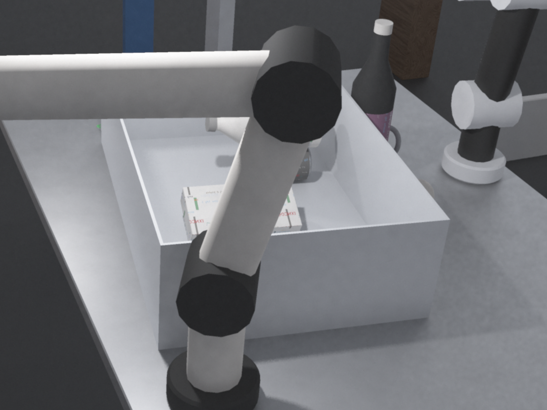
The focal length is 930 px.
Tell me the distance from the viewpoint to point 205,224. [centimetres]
Depth: 145 centimeters.
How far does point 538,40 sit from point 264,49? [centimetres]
It's about 441.8 centimeters.
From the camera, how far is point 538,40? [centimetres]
Around 508.2 centimeters.
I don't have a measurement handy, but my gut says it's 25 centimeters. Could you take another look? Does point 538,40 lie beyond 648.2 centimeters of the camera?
No.
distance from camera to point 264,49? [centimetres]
Approximately 97.5 centimeters.
